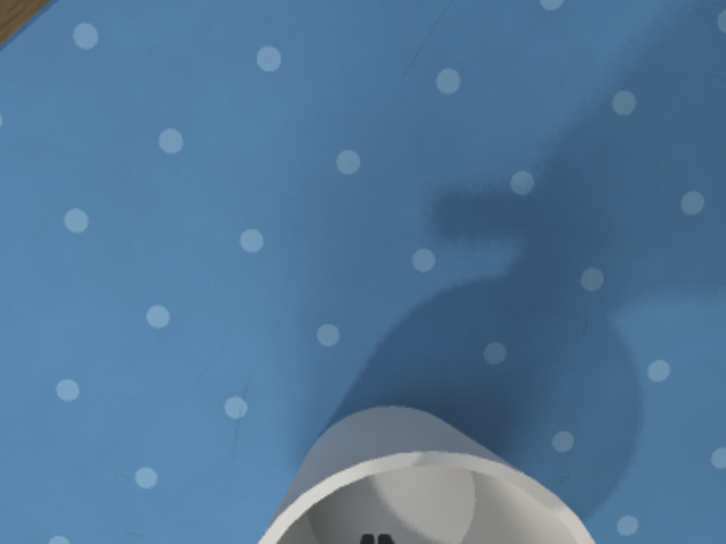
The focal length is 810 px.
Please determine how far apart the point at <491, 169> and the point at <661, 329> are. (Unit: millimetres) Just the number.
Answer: 69
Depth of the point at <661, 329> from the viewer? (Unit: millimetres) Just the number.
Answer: 241
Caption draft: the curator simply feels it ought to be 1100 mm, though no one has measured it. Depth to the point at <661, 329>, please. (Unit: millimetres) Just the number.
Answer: 241
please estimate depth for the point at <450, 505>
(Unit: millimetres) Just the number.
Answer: 238
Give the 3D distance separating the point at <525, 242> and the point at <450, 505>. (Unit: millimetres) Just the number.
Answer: 80
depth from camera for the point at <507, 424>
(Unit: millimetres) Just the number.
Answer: 241
